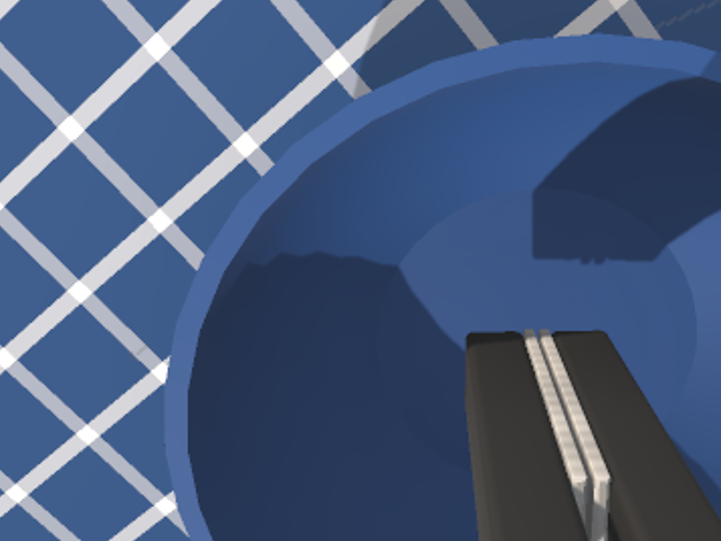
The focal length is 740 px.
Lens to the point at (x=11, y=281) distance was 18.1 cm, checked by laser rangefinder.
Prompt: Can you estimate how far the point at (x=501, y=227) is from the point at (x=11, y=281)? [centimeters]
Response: It comes to 11.5 cm.

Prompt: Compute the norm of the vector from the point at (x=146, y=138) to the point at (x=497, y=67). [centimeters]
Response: 9.1 cm

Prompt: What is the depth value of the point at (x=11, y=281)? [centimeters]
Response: The depth is 18.1 cm.

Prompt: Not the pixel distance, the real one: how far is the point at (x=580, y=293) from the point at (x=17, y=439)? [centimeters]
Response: It comes to 14.4 cm.

